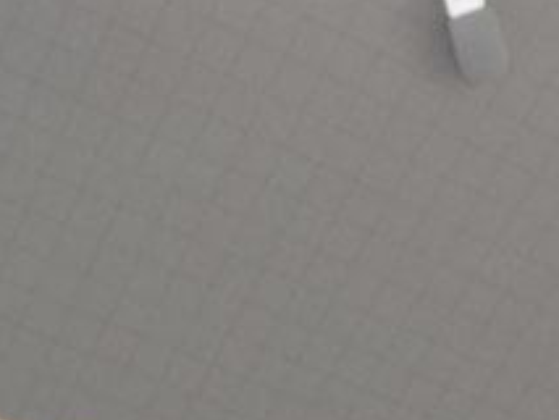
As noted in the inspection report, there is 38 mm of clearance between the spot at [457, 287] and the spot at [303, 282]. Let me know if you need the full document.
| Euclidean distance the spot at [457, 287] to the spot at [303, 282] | 38 mm |
